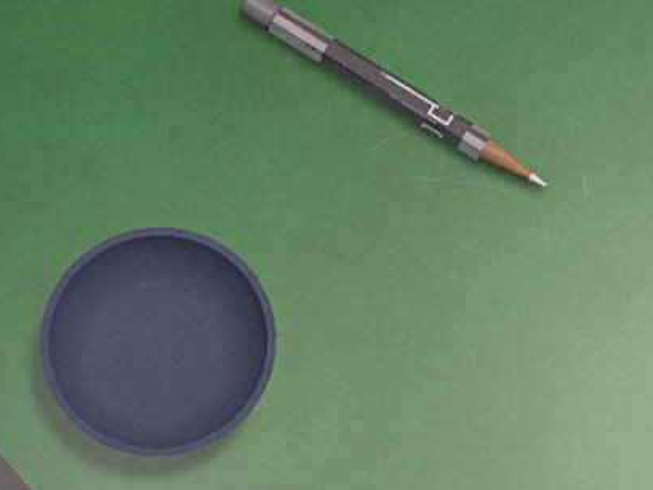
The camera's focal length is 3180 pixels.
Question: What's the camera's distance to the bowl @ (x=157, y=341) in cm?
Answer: 112.2

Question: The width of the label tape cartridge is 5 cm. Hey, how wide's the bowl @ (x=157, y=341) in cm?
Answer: 8.2

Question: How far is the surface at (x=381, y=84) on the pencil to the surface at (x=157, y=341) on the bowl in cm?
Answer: 12.2

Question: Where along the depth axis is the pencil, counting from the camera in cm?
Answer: 113.7

